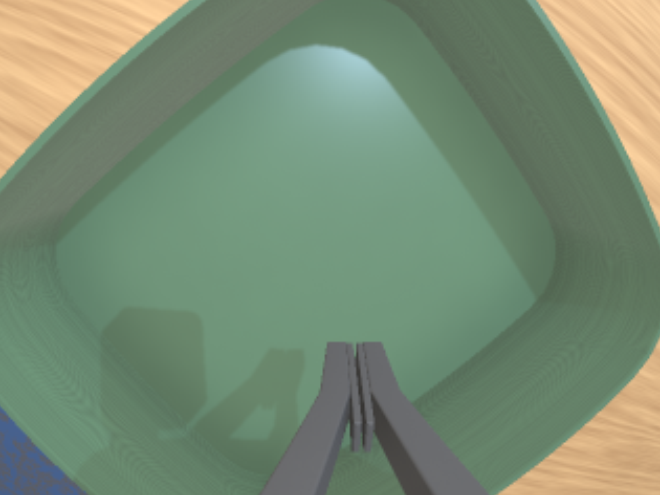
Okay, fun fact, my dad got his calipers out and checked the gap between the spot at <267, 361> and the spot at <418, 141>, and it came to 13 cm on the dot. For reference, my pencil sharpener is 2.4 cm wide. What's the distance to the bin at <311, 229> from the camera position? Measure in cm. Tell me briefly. 20.3 cm.
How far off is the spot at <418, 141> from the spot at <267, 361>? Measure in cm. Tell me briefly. 13 cm
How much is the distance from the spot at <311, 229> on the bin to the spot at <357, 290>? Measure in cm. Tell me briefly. 3.7 cm
